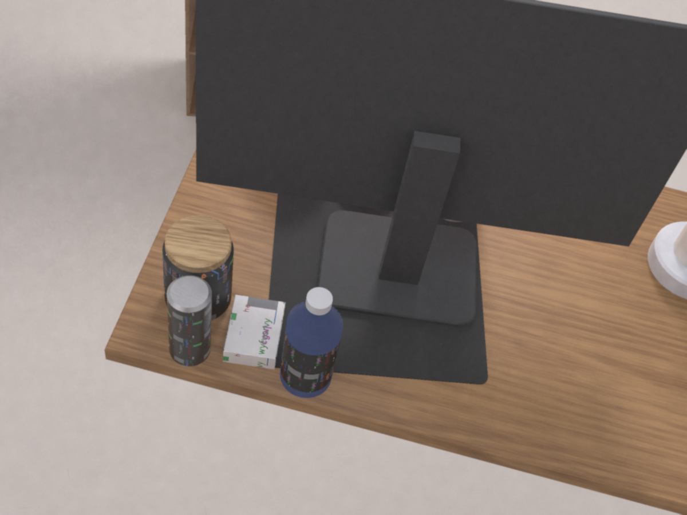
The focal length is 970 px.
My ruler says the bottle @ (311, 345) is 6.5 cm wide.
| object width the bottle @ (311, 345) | 6.5 cm |
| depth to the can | 115.3 cm |
